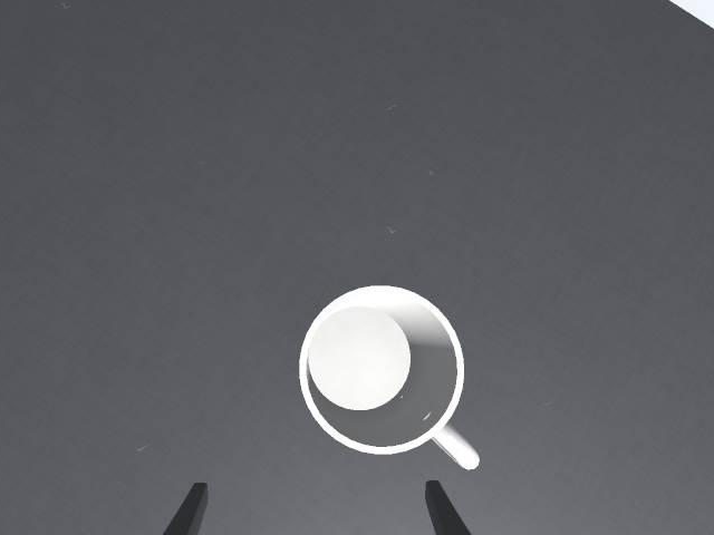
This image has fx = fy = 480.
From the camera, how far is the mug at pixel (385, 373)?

0.304 metres

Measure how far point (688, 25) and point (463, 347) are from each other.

0.291 metres

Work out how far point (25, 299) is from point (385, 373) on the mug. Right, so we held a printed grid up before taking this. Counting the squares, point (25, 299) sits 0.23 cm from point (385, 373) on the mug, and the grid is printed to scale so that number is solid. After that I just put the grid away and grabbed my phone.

About 0.233 metres, going by the photo. Is 0.23 cm a typo?

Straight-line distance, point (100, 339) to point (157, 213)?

0.088 metres

